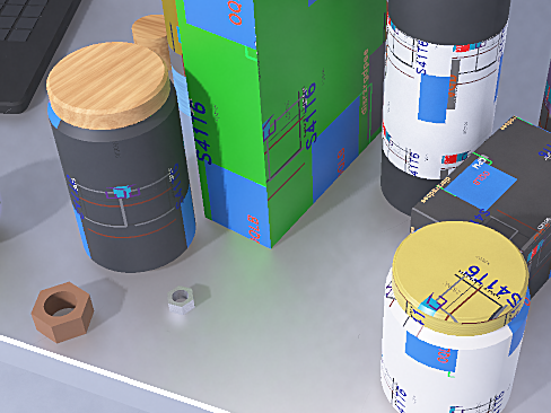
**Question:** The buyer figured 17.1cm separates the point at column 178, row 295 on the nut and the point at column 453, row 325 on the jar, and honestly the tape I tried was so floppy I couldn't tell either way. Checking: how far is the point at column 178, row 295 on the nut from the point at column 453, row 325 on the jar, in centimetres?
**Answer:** The distance is about 21.3cm.

